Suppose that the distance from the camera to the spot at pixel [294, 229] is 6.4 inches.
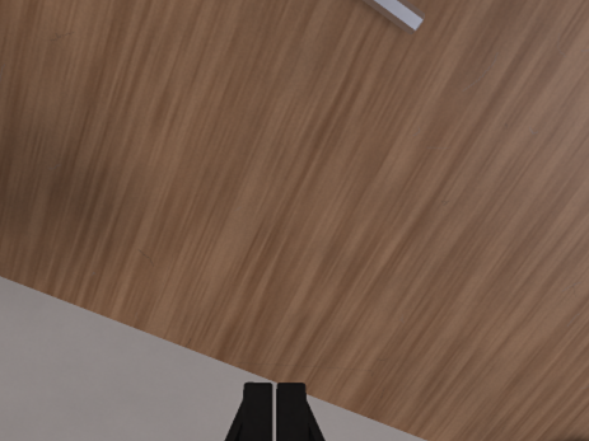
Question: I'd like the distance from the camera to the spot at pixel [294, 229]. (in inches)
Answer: That's 6.4 inches.

